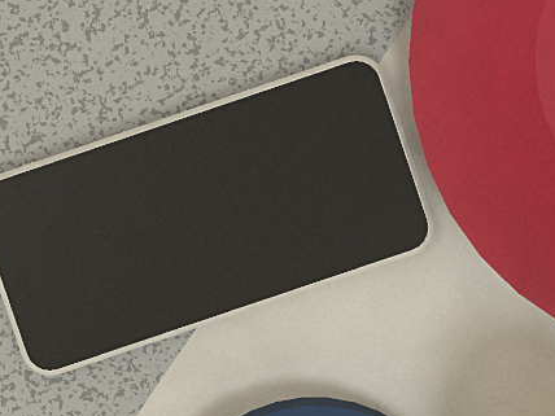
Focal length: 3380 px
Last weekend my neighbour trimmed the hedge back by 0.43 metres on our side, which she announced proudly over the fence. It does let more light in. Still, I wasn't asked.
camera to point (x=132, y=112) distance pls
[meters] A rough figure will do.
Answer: Around 1.2 metres.
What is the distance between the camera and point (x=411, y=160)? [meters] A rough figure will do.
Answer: Around 1.2 metres.
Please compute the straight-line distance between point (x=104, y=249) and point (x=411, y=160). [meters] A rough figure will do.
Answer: Around 0.11 metres.
